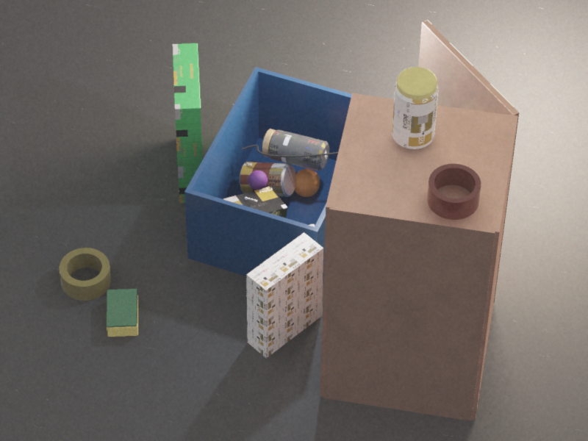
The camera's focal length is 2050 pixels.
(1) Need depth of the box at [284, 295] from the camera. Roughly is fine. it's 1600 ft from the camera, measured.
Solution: I think there's been a mix-up: it looks like 14 ft, not 1600 ft.
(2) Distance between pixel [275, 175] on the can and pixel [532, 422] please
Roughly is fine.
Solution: around 3 ft
